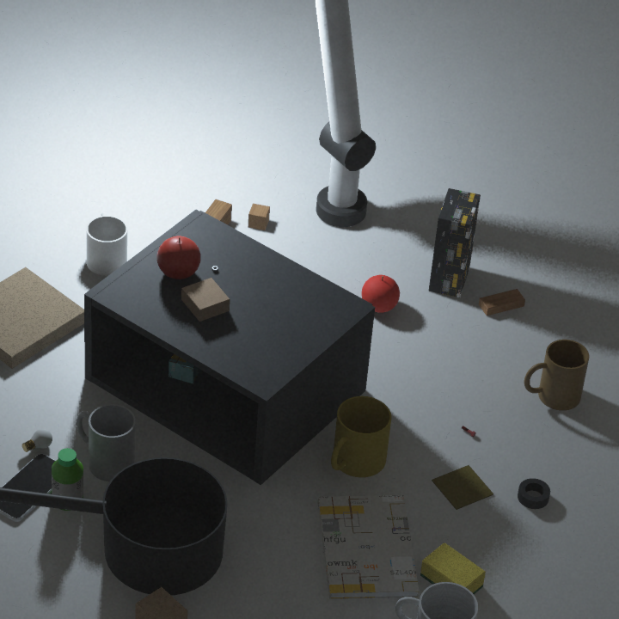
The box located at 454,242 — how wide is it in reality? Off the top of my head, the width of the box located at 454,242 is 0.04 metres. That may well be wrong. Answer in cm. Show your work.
Depth ≈ 403.7 cm
Edge pixels: (435, 240), (472, 245)
Apparent span = sqrt((472 - 435)^2 + (245 - 240)^2) = 37 px
Focal length ≈ 2220 px
Real span = depth * apparent span / focal length = 403.7 * 37 / 2220 = 6.7 cm
